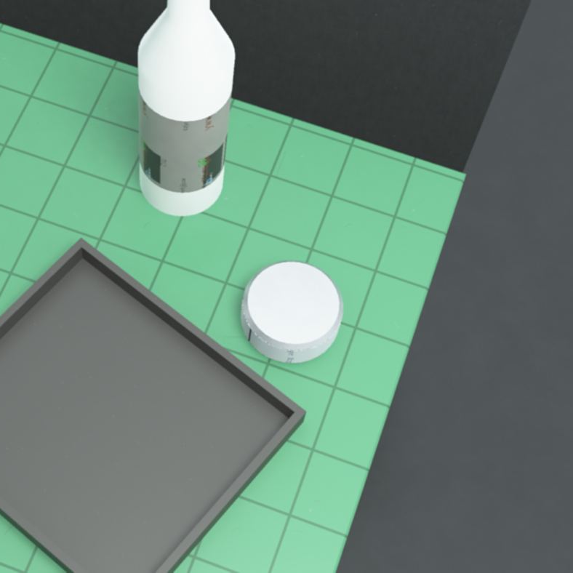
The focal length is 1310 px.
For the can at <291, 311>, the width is 8.3cm.
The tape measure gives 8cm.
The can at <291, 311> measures 8cm across.
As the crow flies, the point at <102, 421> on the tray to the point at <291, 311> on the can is 17.6cm.
